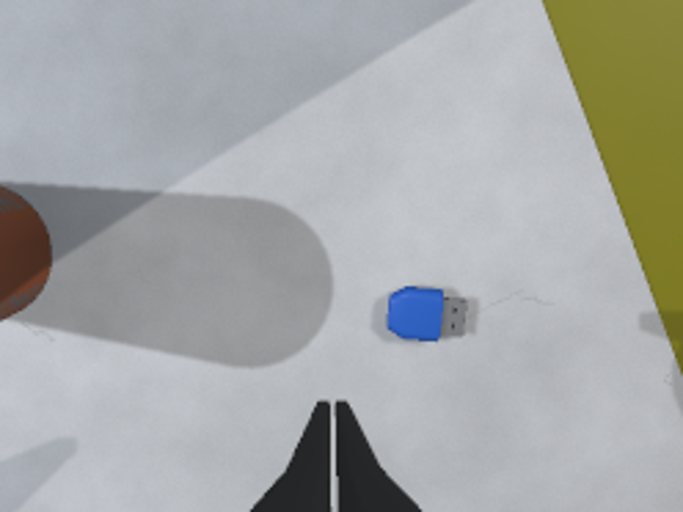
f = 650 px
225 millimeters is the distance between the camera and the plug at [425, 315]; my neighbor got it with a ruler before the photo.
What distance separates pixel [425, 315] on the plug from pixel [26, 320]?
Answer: I get 144 millimeters.
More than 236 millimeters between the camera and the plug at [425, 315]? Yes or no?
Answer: No
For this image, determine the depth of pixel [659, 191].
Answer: The camera is 225 millimeters from pixel [659, 191].
